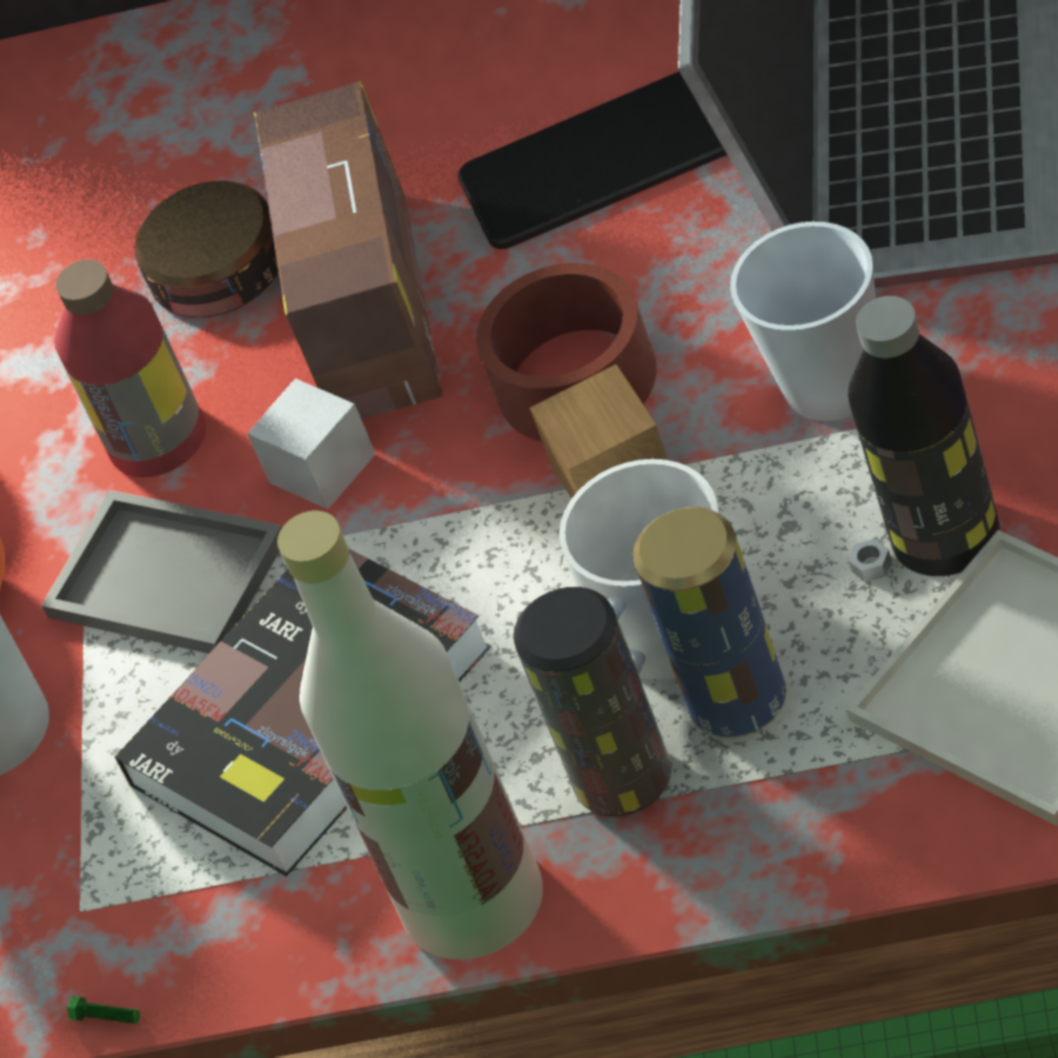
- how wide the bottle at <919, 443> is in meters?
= 0.06
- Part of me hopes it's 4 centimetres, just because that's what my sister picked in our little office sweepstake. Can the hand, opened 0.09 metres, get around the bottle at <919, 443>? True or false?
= True.
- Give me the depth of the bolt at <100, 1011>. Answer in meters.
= 2.27
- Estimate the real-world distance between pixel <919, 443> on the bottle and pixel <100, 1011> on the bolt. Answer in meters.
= 0.51
